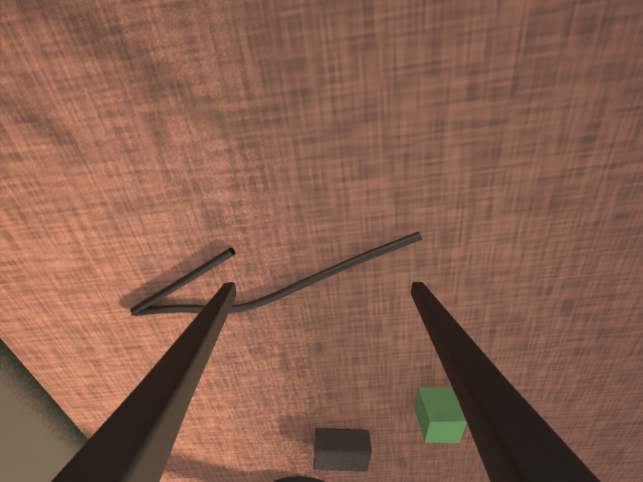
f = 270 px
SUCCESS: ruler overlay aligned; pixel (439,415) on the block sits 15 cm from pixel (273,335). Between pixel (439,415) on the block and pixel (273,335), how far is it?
15 cm.

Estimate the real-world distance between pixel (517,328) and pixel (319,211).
18.2 cm.

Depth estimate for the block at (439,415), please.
22.1 cm.

